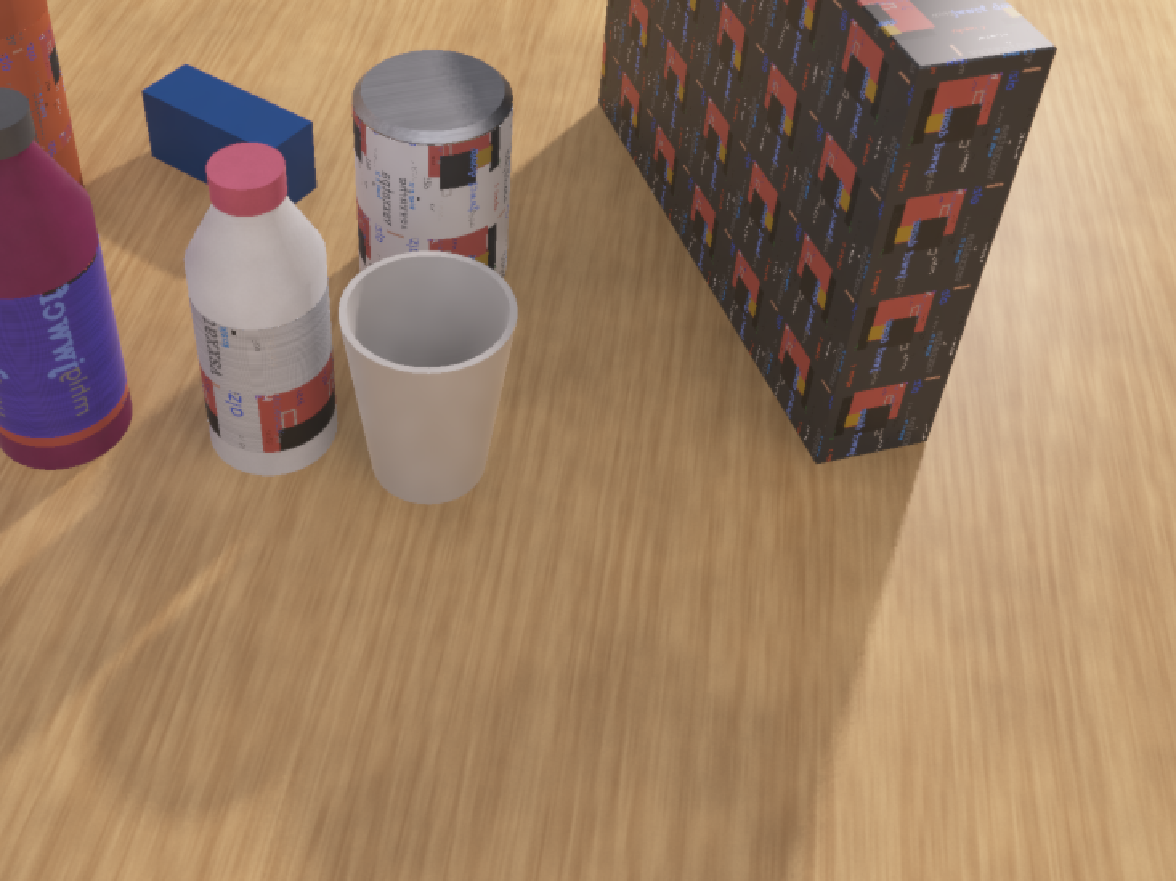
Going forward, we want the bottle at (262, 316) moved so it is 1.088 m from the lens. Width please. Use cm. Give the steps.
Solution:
Depth ≈ 57.0 cm
Opposite edges: (191, 314), (329, 303)
Size in the image = √((329 − 191)² + (314 − 303)²) = 138 px
Focal length ≈ 1420 px
True size = depth × size in the image ÷ focal length = 57.0 × 138 ÷ 1420 = 5.5 cm
